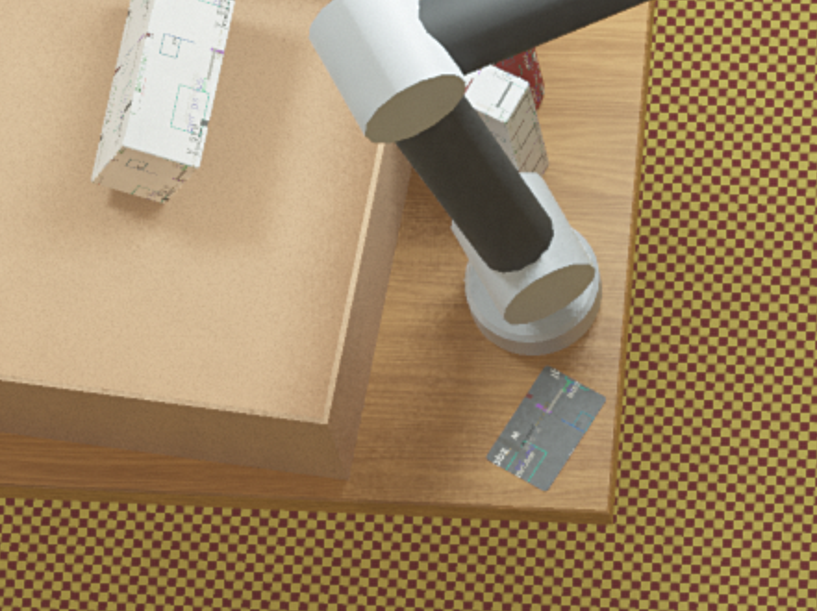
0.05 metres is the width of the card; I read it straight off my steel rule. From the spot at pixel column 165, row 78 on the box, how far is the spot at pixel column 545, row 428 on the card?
0.37 metres
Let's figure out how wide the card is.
0.05 metres
